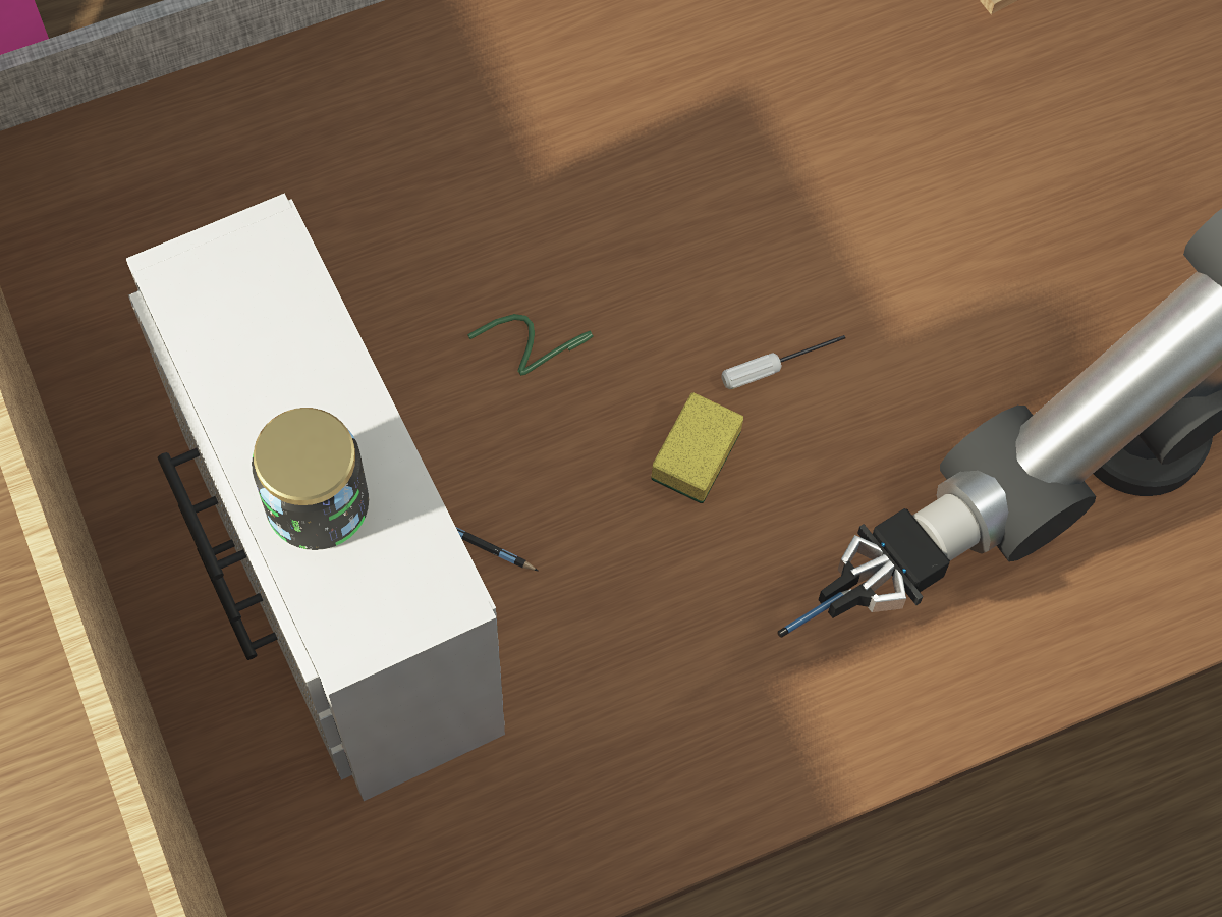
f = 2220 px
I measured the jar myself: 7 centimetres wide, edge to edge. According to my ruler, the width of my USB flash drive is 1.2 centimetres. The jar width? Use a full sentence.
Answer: Edge to edge, the jar spans 7 centimetres.
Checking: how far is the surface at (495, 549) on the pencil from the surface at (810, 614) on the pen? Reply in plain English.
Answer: Straight-line distance, the surface at (495, 549) on the pencil to the surface at (810, 614) on the pen: 28 centimetres.
